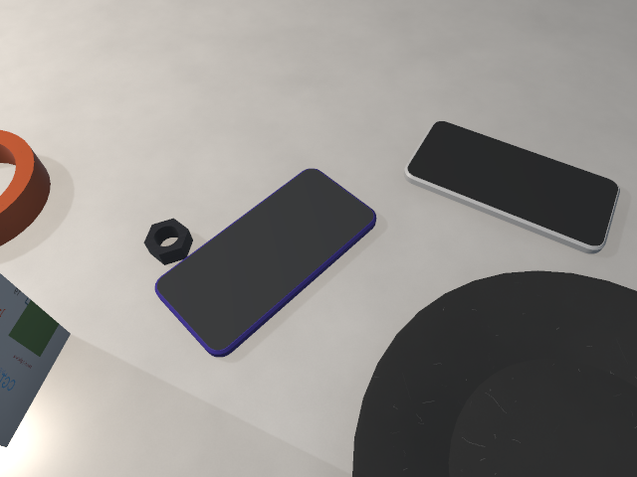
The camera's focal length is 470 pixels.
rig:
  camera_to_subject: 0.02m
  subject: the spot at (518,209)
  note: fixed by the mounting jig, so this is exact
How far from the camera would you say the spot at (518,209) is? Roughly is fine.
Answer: Roughly 0.32m. The 0.02m figure must have the wrong number or unit.
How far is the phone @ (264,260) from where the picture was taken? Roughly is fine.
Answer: ~0.3m.
